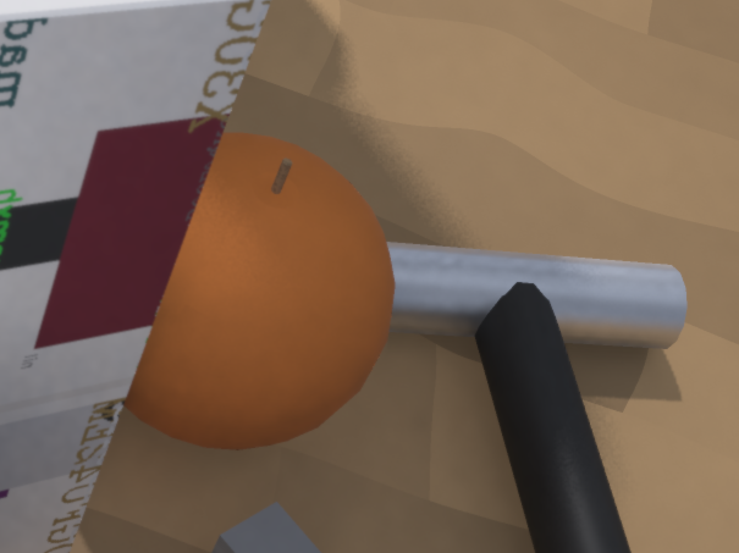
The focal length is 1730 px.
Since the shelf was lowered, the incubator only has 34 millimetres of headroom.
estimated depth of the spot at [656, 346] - 537 millimetres.
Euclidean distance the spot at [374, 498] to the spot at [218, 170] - 106 millimetres.
